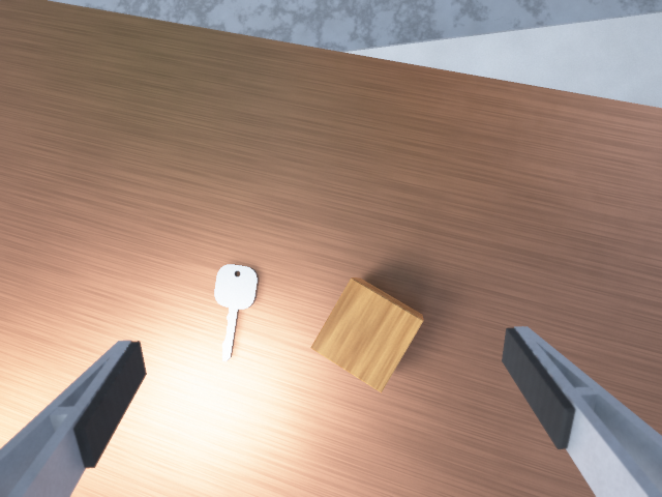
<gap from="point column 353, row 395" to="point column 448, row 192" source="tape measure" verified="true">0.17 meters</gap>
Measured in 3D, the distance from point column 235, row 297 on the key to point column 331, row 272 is 0.08 meters.
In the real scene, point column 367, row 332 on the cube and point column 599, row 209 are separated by 0.19 meters, point to point.
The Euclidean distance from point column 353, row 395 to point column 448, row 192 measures 0.17 meters.
